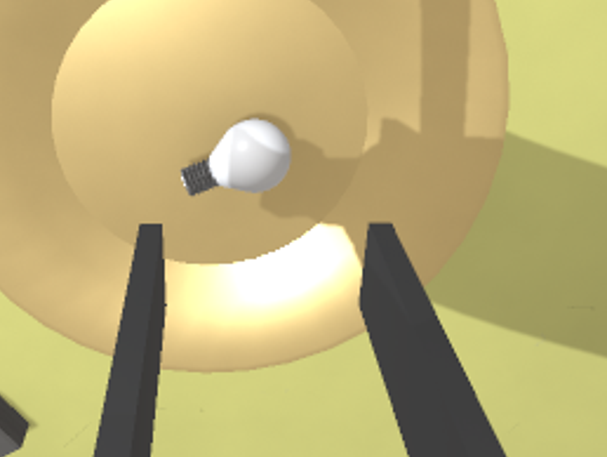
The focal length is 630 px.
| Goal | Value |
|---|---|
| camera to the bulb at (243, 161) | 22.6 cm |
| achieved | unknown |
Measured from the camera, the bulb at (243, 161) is 22.3 cm away.
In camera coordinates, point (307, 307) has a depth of 27.8 cm.
